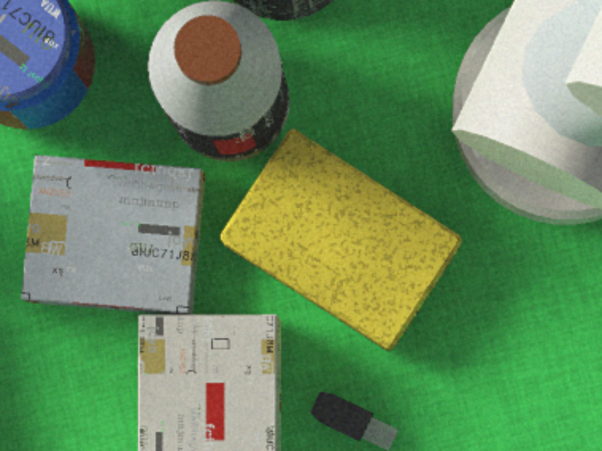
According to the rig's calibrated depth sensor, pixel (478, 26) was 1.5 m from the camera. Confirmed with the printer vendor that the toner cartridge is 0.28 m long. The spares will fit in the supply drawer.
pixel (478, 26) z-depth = 1.5 m.
